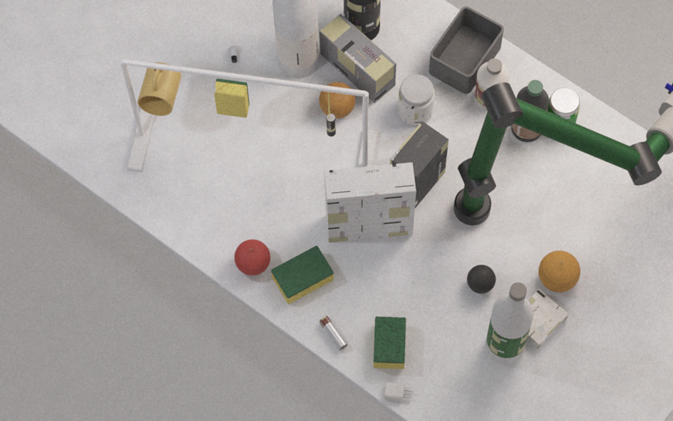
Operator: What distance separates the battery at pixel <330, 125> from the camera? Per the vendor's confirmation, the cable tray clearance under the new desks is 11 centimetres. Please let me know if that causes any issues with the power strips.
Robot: 324 centimetres
